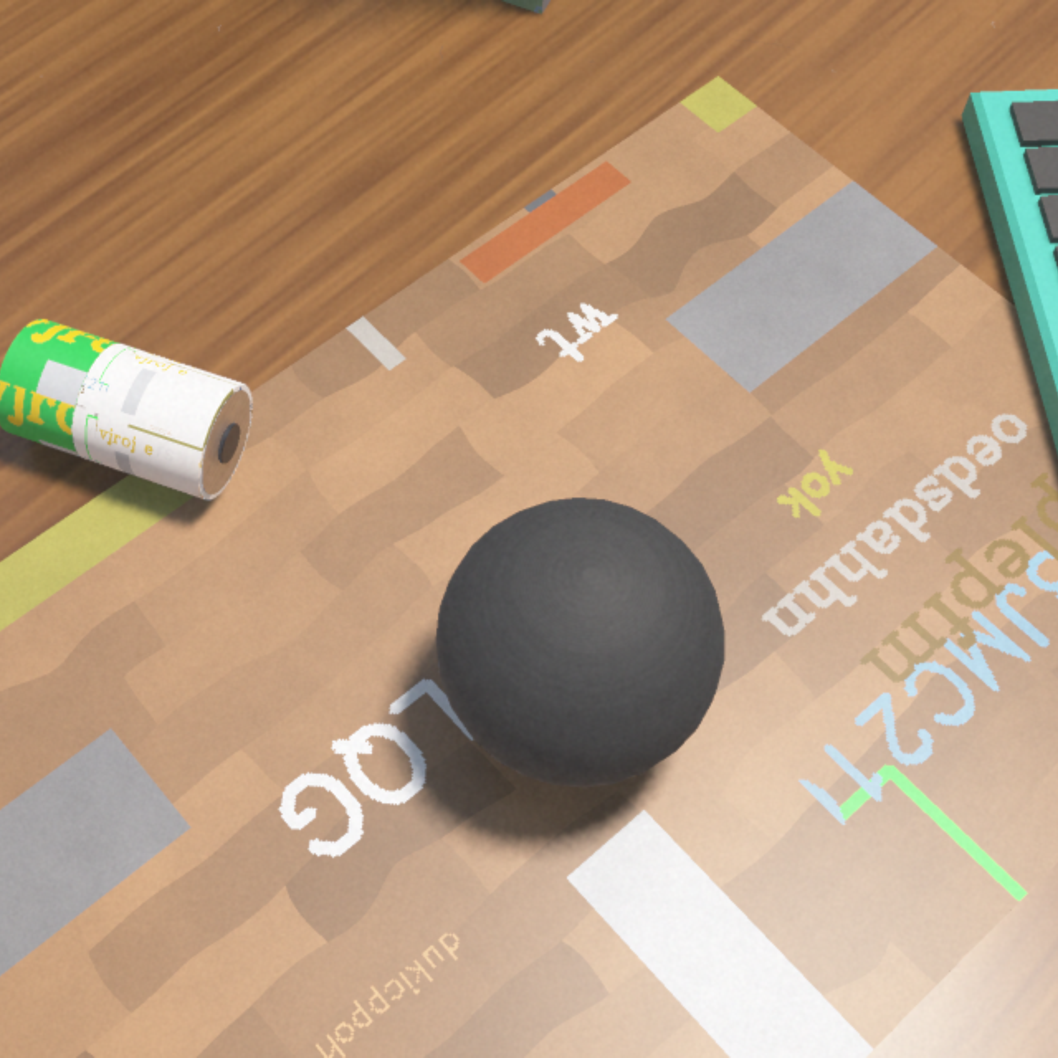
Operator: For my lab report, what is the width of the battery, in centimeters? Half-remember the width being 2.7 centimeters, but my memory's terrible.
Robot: about 3.2cm
